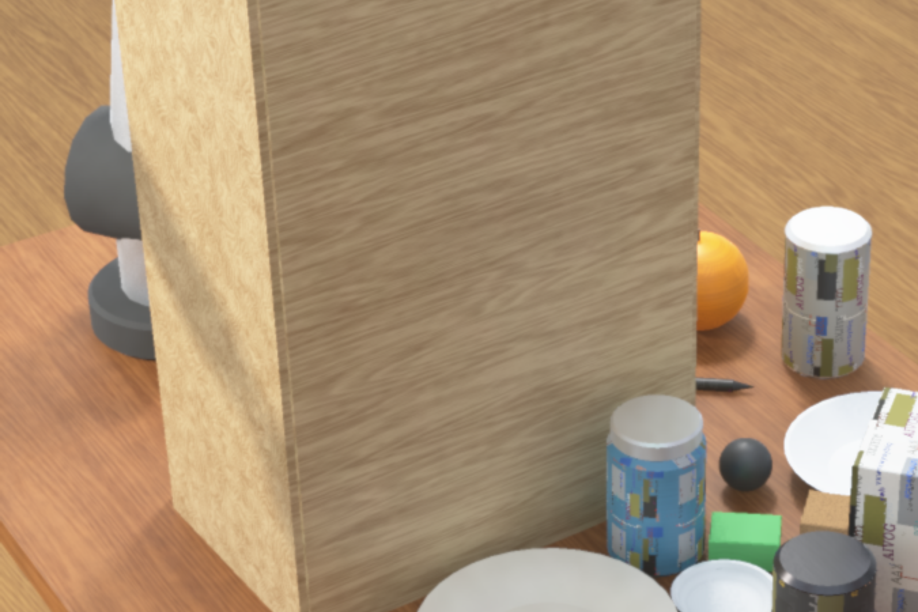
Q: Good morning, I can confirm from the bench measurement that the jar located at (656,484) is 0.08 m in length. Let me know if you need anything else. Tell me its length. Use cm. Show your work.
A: True size ~ 8.0 cm (as stated)
There's nothing to calculate: the length is 8.0 cm.
